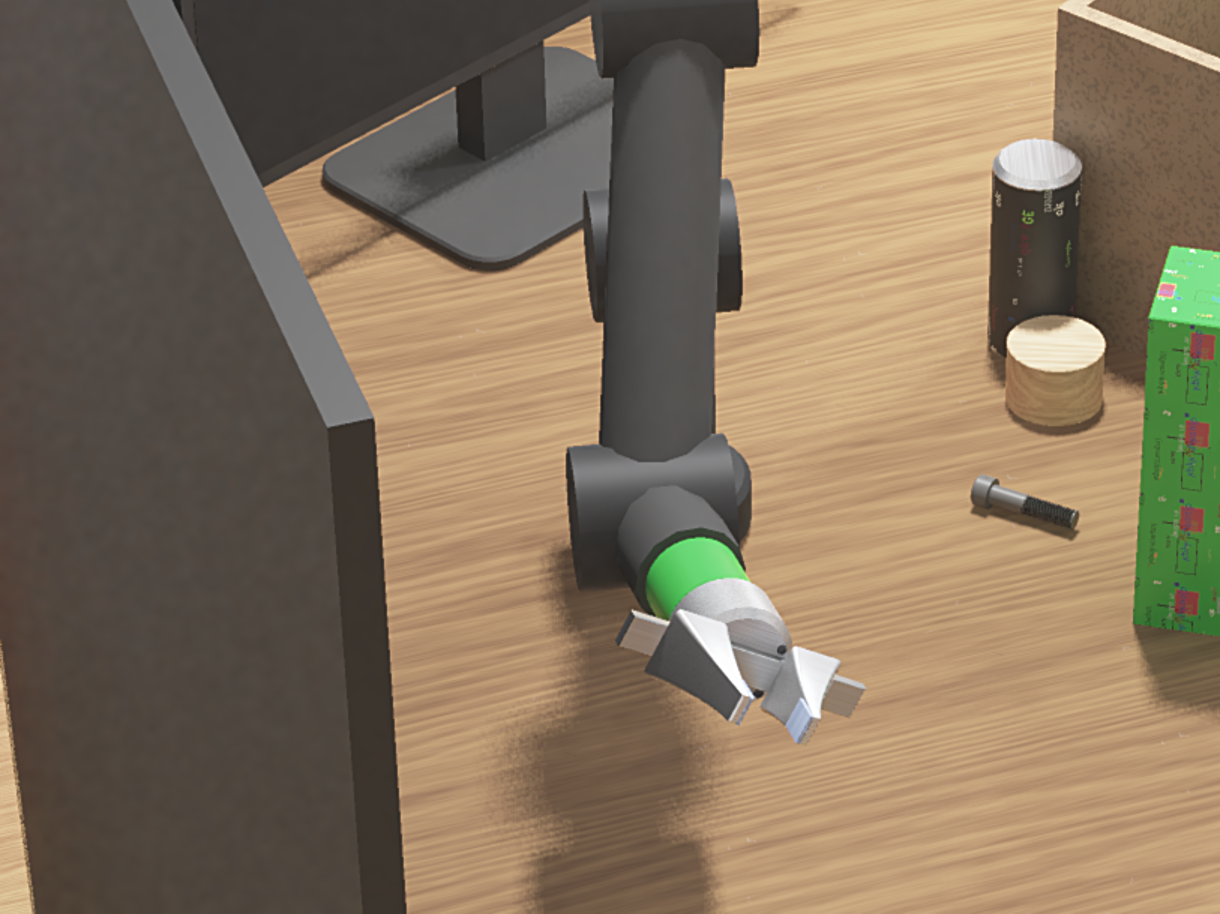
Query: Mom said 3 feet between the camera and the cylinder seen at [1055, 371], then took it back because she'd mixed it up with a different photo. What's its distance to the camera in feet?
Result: 9 feet.
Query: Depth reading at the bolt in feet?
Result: 9 feet.
